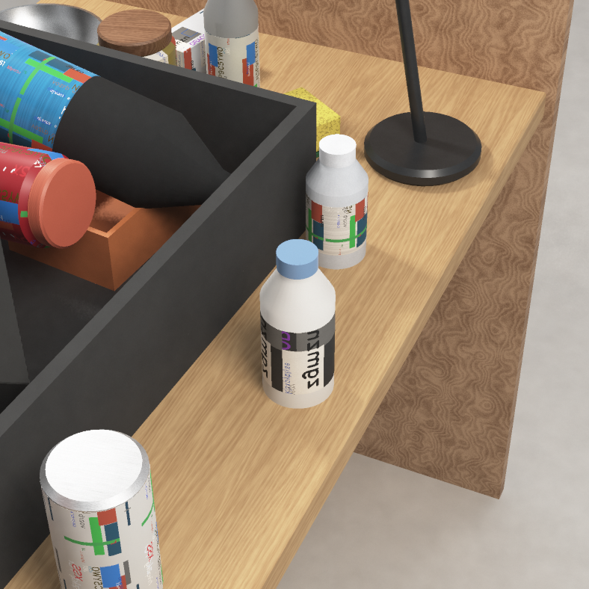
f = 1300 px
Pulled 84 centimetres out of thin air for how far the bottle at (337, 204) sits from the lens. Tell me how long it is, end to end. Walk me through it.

Distance ≈ 108.0 cm
Endpoints: (337, 134), (337, 268)
Size in the image = 268 − 134 = 134 px
Real size = distance × size in the image ÷ focal length = 108.0 × 134 ÷ 1300 = 11.1 cm
